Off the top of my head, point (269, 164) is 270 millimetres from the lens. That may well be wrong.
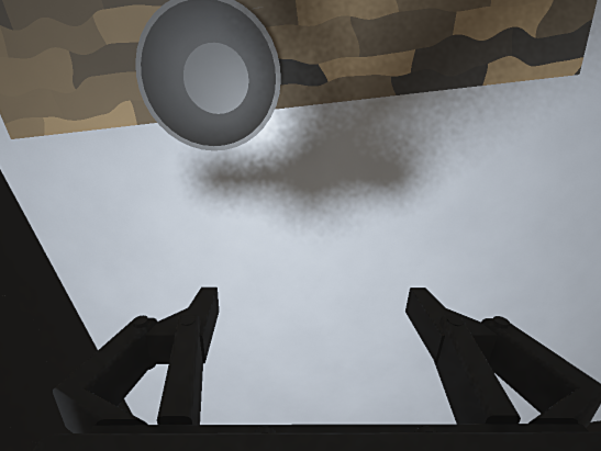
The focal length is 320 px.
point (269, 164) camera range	246 millimetres
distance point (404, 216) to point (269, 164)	121 millimetres
